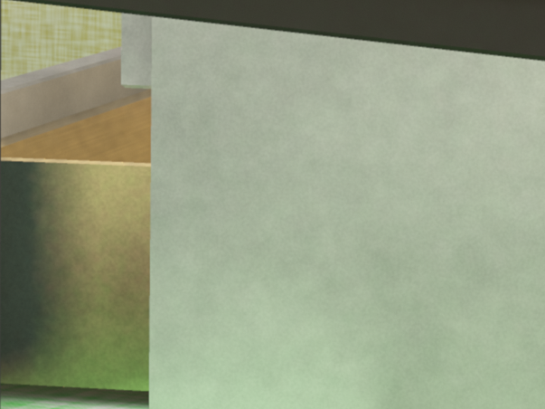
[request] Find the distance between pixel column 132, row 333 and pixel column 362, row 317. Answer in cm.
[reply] 7 cm
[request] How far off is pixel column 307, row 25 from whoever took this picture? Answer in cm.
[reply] 75 cm
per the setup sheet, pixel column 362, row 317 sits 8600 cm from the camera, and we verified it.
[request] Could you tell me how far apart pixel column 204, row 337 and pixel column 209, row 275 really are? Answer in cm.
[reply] 2 cm
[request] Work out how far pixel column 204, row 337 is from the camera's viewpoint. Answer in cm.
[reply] 114 cm
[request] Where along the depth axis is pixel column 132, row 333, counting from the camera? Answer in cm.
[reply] 116 cm
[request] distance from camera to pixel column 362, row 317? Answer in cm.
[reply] About 113 cm, going by the photo. Is 8600 cm a typo?
